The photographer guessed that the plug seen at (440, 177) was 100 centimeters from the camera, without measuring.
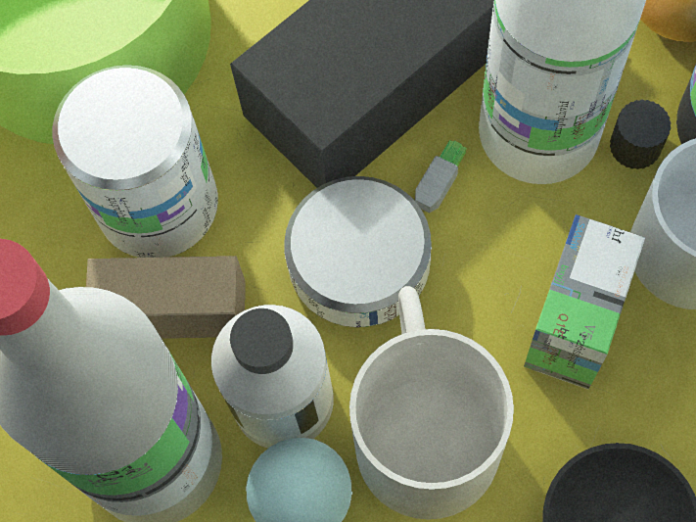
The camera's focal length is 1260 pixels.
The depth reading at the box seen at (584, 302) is 66.6 centimeters.
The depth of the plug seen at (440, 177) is 75.8 centimeters.
